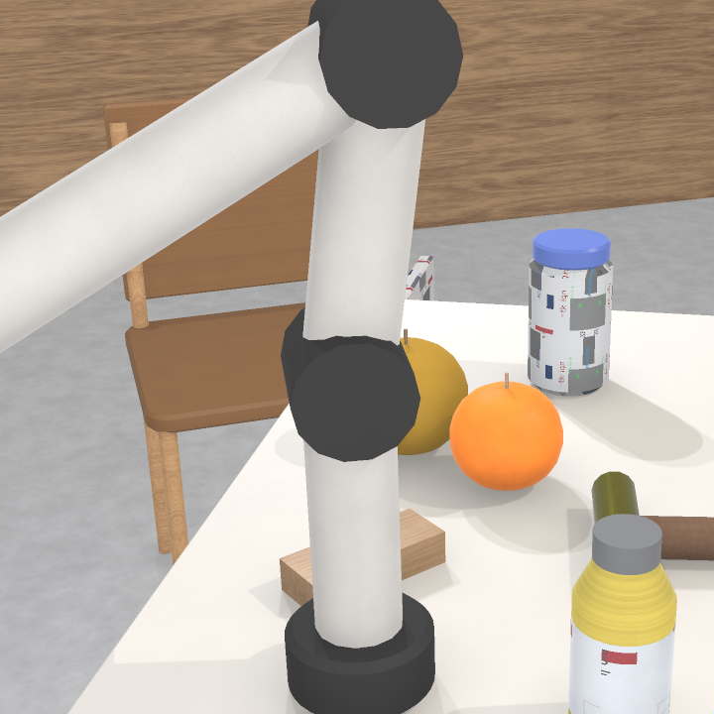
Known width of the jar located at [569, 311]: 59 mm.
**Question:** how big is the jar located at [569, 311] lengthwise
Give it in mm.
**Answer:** 122 mm

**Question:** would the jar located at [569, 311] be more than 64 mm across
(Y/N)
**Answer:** N

